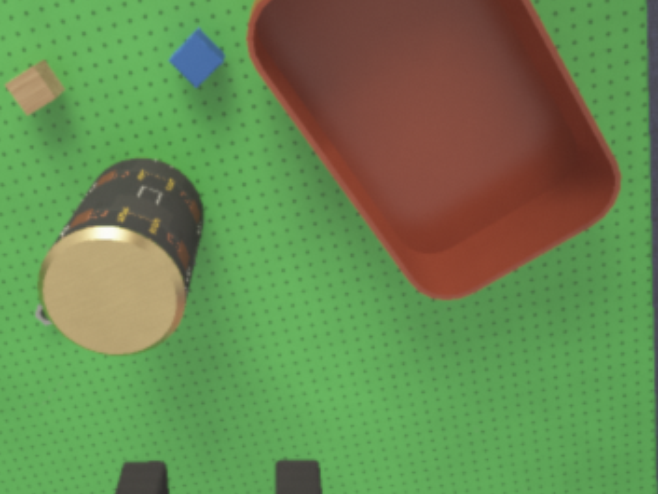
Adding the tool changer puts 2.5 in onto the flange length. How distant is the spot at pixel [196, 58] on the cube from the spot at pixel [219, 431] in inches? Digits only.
10.9
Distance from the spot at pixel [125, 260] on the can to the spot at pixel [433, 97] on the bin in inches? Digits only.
7.9
